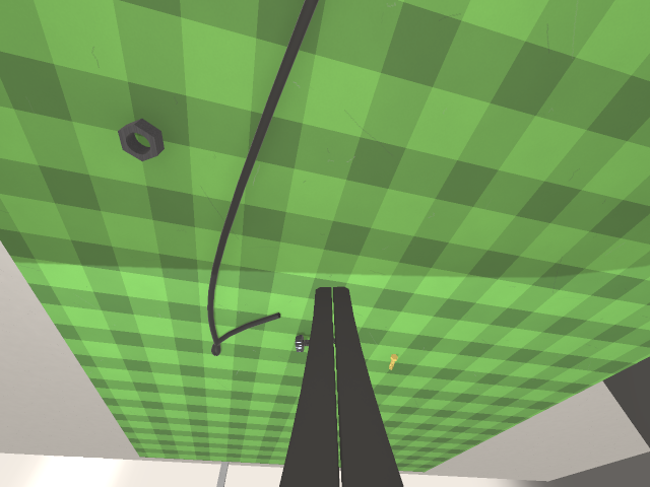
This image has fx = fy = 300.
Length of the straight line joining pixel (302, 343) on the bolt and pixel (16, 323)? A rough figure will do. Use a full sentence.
Measured in 3D, the distance from pixel (302, 343) on the bolt to pixel (16, 323) is 216 cm.
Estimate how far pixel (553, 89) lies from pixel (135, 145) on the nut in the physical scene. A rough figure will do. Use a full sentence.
Measured point to point, pixel (135, 145) on the nut and pixel (553, 89) are 20 cm apart.
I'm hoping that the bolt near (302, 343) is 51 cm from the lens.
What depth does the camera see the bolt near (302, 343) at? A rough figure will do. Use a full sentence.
Seen from the camera, the bolt near (302, 343) lies at a depth of 26 cm.
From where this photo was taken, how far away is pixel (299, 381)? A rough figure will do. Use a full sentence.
The z-distance from the camera to pixel (299, 381) is 33 cm.
